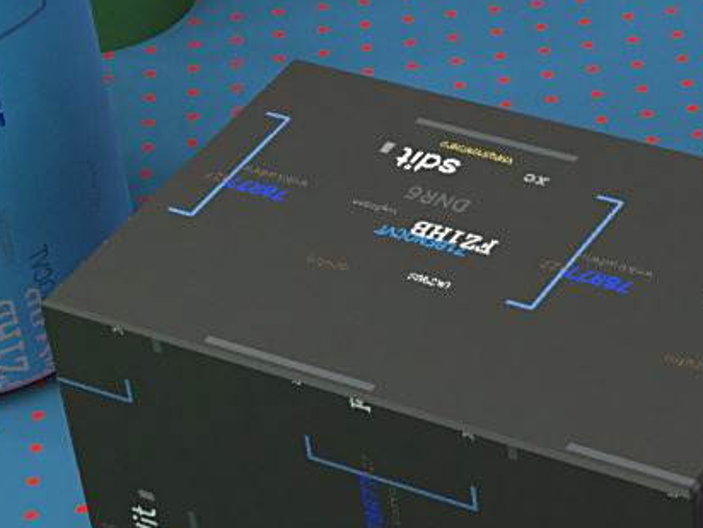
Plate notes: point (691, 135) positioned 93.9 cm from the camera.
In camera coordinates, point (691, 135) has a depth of 93.9 cm.
